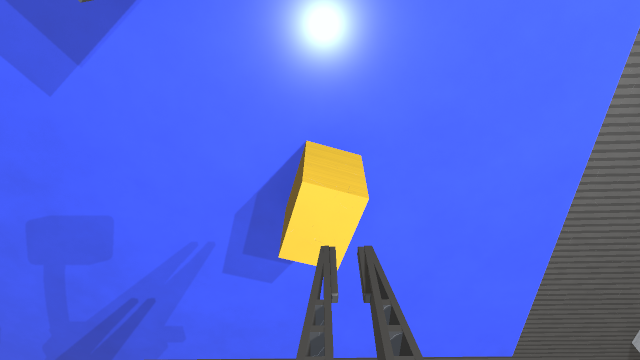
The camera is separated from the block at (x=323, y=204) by 258 millimetres.
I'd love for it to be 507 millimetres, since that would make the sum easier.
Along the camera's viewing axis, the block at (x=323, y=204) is 258 millimetres out.
